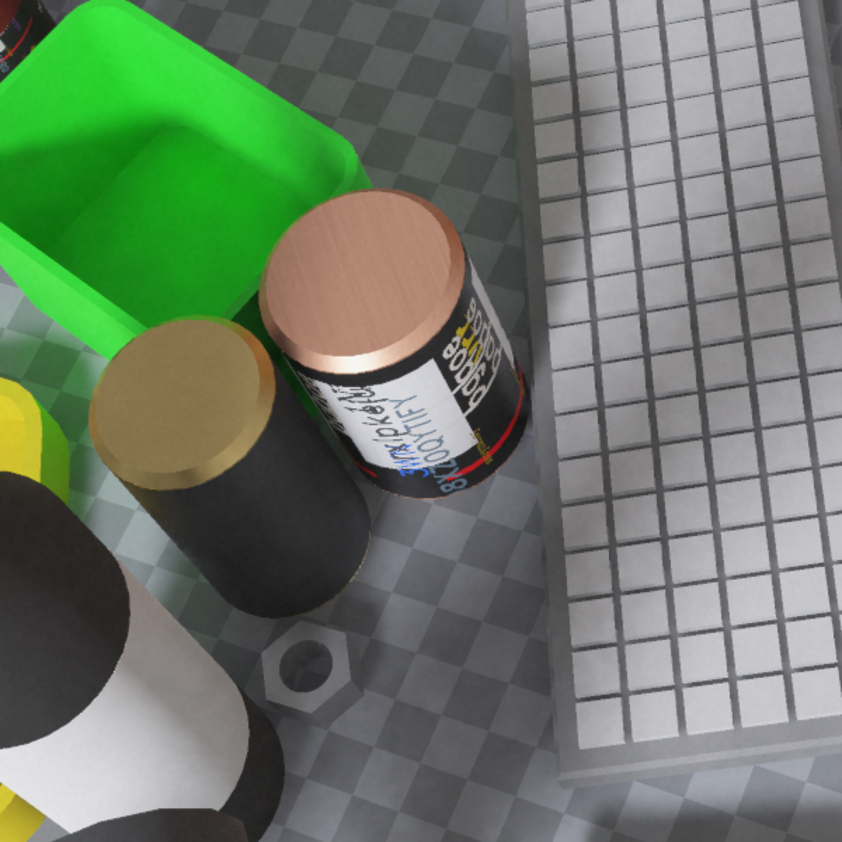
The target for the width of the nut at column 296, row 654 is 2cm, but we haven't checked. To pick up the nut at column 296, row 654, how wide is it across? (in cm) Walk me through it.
Distance ≈ 81.1 cm
Endpoints: (274, 706), (351, 641)
Apparent size = √((351 - 274)² + (706 - 641)²) = 101 px
Focal length ≈ 2250 px
True size = distance · apparent size / focal length = 81.1 · 101 / 2250 = 3.6 cm
